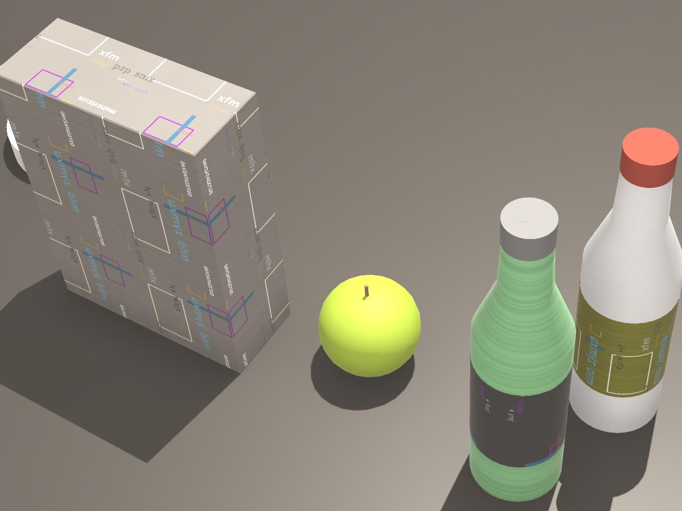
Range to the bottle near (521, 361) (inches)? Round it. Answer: 28 inches
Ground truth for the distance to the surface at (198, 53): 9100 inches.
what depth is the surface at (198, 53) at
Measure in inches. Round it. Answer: About 45 inches, going by the photo. Is 9100 inches a typo?
